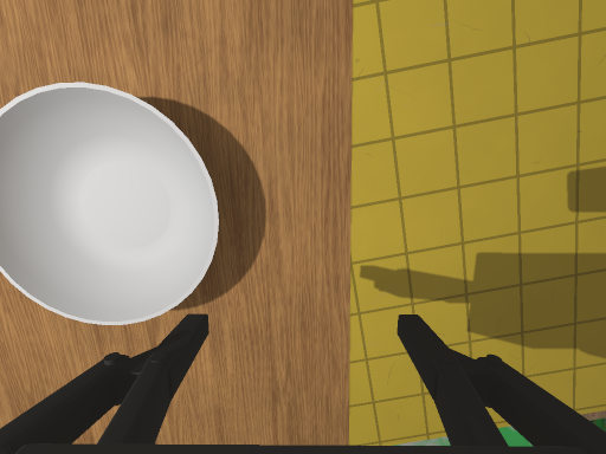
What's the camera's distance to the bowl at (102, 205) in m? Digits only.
0.247

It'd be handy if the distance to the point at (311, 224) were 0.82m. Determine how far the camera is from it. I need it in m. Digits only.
0.257

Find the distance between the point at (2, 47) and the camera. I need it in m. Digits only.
0.224

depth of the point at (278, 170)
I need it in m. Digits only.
0.246

